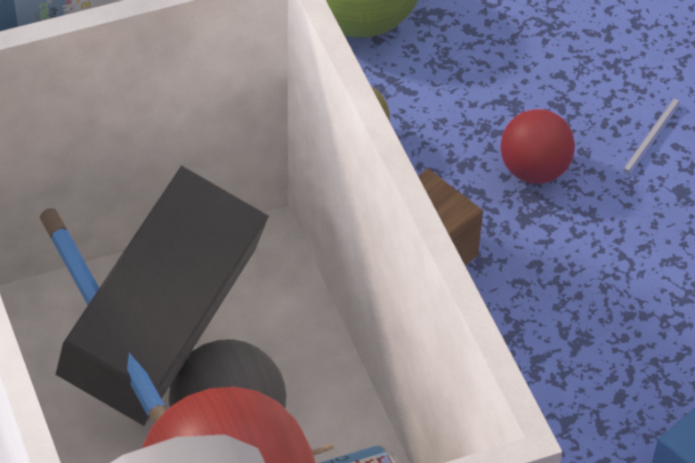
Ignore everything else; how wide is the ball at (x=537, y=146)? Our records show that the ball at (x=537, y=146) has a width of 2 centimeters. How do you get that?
Real span = 2.0 cm (your figure)
No estimate is needed, so the answer is 2.0 cm.
